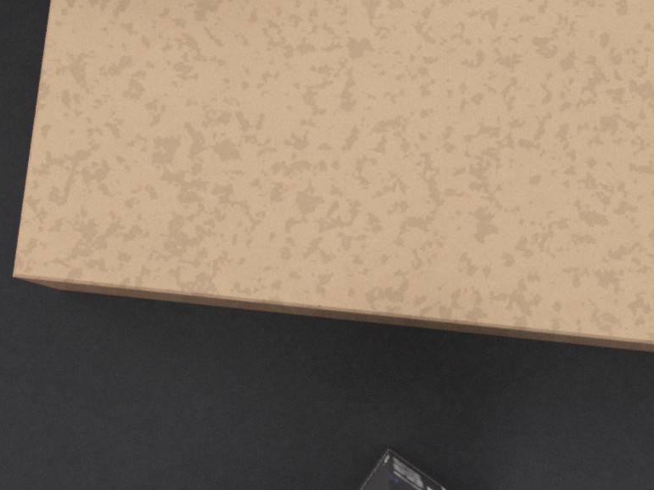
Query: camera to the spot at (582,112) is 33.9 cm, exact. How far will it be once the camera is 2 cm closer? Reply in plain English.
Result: That comes to 31.9 cm.
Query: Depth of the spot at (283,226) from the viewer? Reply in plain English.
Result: The distance between the lens and the spot at (283,226) is 34 cm.
